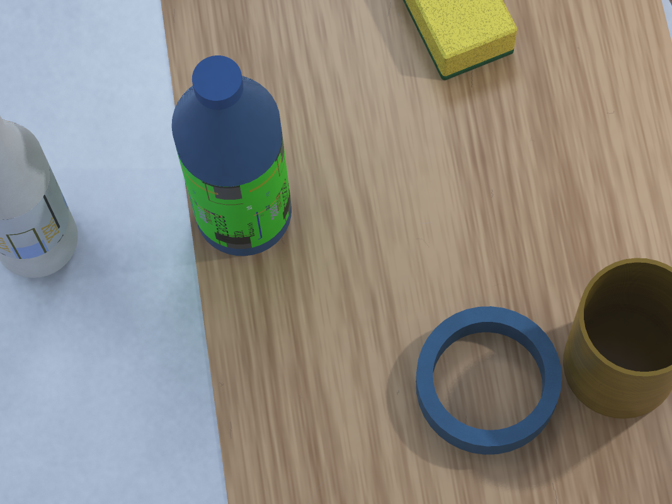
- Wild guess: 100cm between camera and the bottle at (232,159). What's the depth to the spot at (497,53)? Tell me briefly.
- It's 130cm away.
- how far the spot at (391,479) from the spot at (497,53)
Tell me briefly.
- The distance is about 32cm.
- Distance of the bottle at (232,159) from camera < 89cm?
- no
